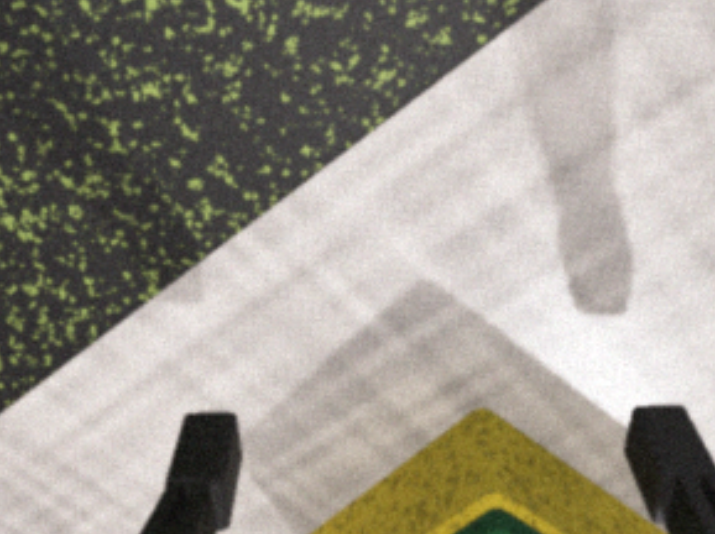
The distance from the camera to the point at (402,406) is 14.7 centimeters.
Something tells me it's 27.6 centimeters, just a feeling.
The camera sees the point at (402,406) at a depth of 14.7 centimeters.
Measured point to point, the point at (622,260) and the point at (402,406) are 5 centimeters apart.
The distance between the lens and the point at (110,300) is 13.6 centimeters.
